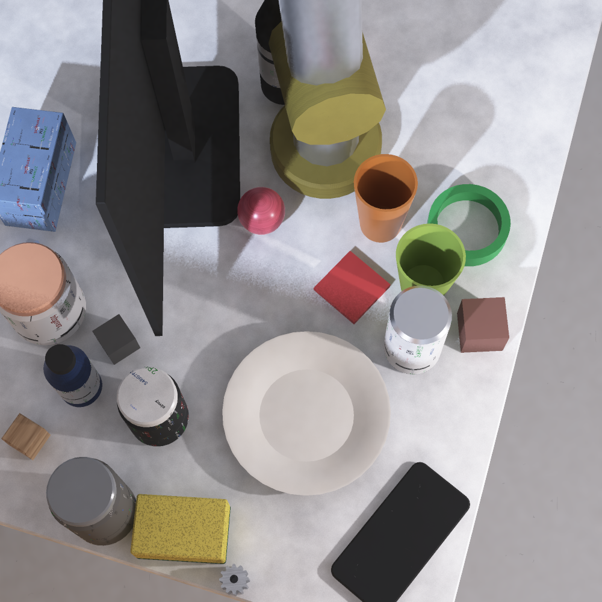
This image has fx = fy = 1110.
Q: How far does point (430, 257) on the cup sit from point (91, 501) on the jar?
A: 481 mm
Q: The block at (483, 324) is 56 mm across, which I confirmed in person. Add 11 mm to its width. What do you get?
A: 67 mm
